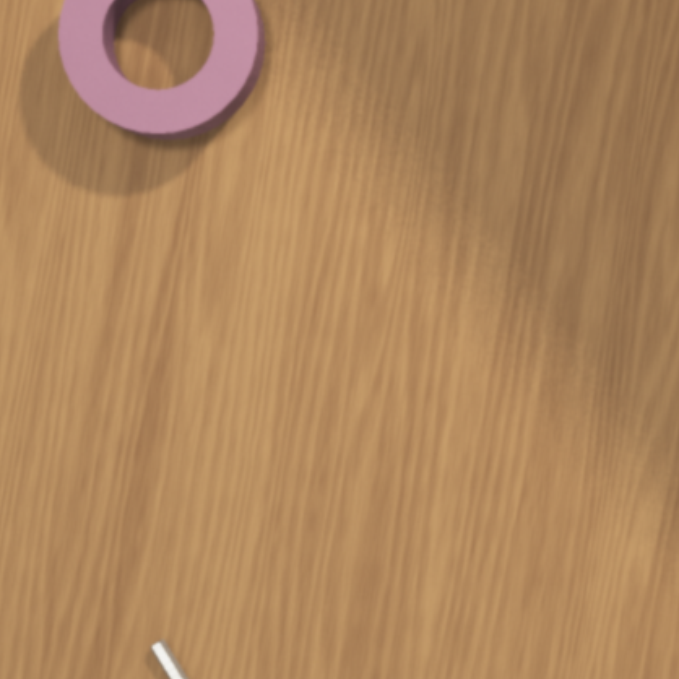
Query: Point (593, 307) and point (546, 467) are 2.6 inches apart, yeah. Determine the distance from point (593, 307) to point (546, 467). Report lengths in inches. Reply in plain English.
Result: It comes to 2.6 inches.
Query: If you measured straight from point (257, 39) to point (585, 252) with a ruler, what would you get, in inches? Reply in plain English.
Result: 6.1 inches
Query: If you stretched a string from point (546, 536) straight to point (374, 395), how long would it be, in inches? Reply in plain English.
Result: It comes to 3.5 inches.
